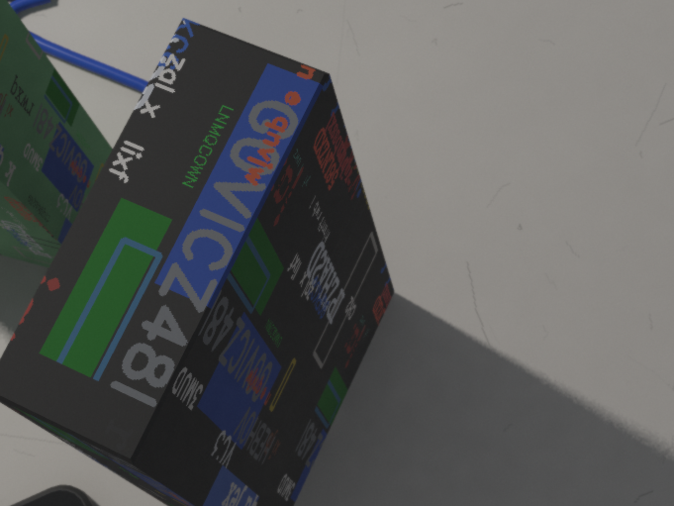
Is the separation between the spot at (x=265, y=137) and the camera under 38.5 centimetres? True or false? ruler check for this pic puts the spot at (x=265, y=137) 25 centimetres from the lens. true
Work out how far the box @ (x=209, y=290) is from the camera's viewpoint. 24.3 centimetres
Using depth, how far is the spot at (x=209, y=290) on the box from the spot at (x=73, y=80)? 18.7 centimetres
